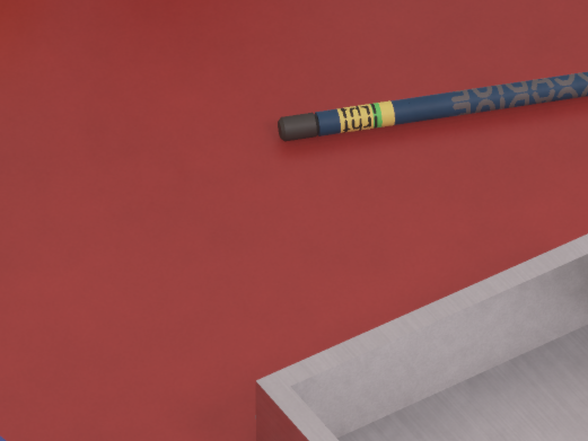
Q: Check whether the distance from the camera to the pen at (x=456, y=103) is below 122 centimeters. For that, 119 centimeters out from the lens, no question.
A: yes
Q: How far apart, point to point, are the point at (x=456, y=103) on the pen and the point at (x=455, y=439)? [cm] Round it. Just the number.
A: 13
